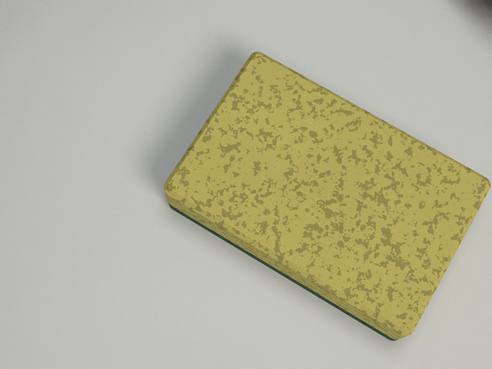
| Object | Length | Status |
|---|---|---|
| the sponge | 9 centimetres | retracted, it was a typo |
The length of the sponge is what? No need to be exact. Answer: Roughly 11 centimetres at its longest.
